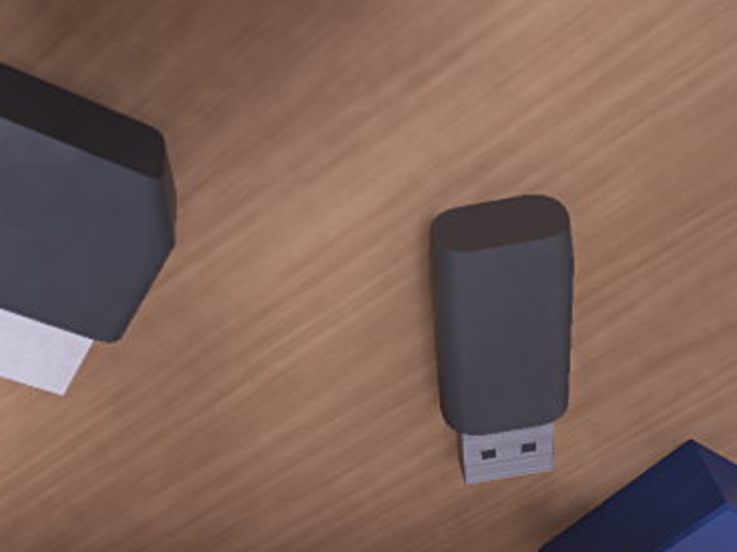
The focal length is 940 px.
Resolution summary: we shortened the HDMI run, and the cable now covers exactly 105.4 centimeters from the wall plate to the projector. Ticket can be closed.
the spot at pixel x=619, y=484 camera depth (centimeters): 14.6
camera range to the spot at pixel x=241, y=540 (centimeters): 14.2
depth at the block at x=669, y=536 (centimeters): 13.6
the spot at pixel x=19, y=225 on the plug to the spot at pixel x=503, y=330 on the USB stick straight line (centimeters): 5.5
